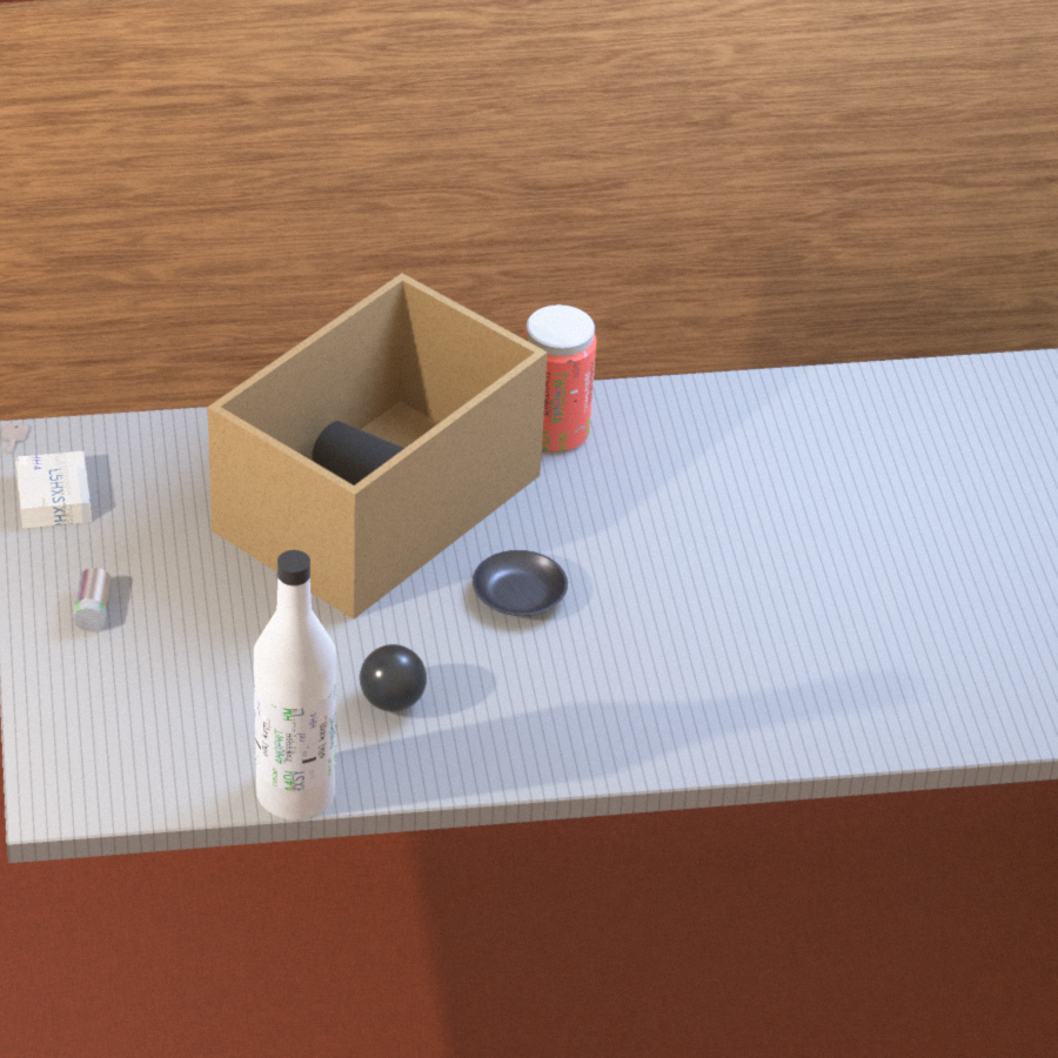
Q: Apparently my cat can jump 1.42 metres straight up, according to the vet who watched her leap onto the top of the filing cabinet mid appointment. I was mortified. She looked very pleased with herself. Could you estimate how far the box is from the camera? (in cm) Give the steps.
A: Physical size ≈ 7.1 cm
Edge pixels: (19, 492), (87, 486)
Size in pixels = √((87 − 19)² + (492 − 486)²) = 68 px
Focal length ≈ 3250 px
Distance from the camera = focal length × physical size / size in pixels = 3250 × 7.1 / 68 = 339.3 cm
